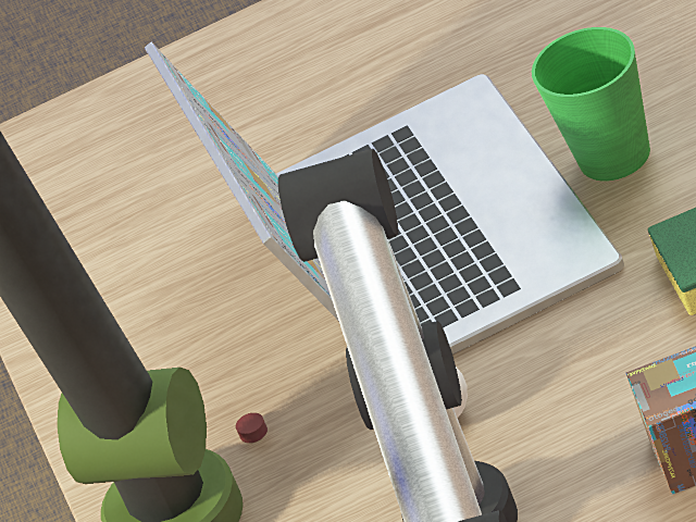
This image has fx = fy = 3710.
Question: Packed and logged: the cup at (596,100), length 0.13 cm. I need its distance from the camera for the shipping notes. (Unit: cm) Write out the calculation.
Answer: 0.13 cm can't be right, so I'll go by the picture.
True size: about 12.8 cm
Endpoints: (568, 33), (637, 170)
Size in the image = sqrt((637 - 568)^2 + (170 - 33)^2) = 153 px
Distance from the camera = focal length * true size / size in the image = 3710 * 12.8 / 153 = 310.4 cm
